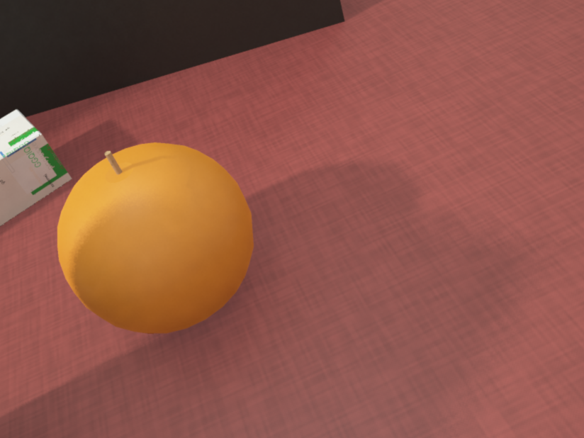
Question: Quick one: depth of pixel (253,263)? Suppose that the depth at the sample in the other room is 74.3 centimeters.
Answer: 30.2 centimeters

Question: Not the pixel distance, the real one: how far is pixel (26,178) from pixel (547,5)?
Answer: 33.6 centimeters

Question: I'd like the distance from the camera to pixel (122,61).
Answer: 44.7 centimeters

